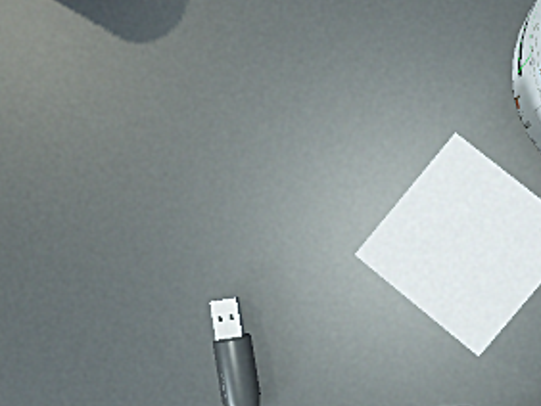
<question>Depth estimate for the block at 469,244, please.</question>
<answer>Approx. 7.4 inches.</answer>
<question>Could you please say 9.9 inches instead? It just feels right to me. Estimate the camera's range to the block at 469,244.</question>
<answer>Approx. 7.4 inches.</answer>
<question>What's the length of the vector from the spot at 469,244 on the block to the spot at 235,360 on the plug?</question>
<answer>Approx. 3.1 inches.</answer>
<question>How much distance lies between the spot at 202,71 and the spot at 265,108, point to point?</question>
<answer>Approx. 0.9 inches.</answer>
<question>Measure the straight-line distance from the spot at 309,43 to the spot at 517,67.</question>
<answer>Approx. 2.5 inches.</answer>
